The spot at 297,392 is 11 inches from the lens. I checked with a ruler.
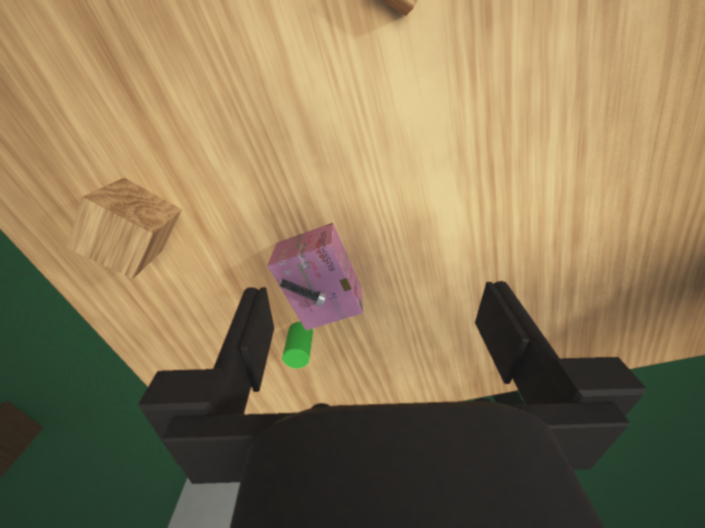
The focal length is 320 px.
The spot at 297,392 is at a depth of 11 inches.
